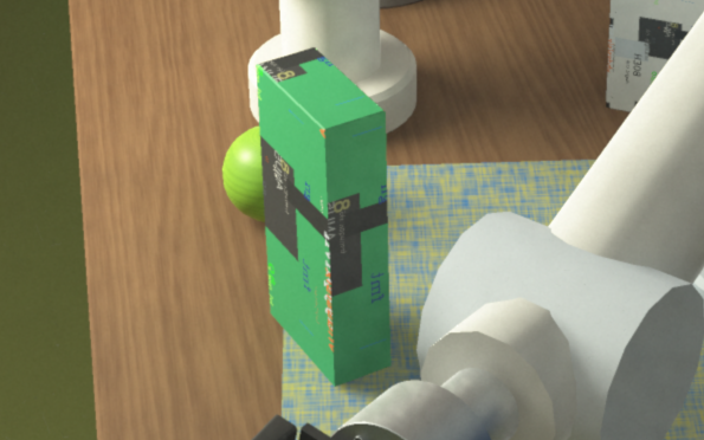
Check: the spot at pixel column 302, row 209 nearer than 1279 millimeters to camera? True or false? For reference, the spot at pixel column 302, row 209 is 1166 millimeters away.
true
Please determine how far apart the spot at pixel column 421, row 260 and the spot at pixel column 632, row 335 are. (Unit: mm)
Straight line: 325 millimeters.
